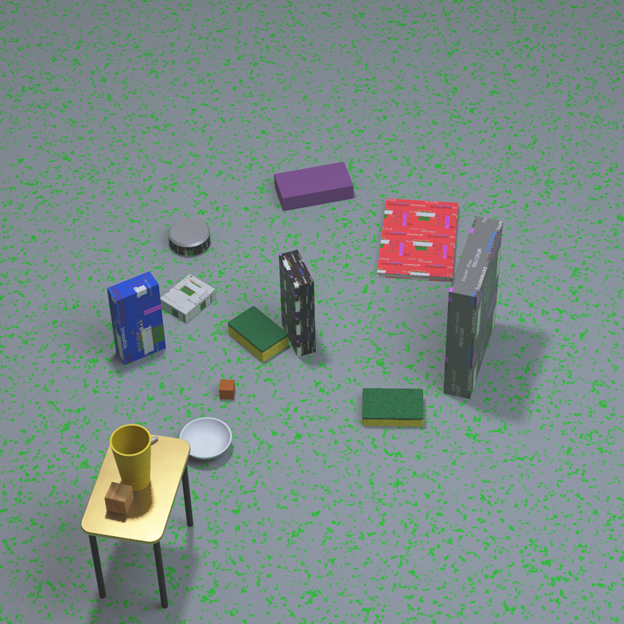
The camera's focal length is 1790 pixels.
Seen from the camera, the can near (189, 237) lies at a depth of 3.63 m.
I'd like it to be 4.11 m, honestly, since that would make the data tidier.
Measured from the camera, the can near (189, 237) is 3.63 m away.
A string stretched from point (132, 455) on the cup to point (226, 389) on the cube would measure 0.5 m.
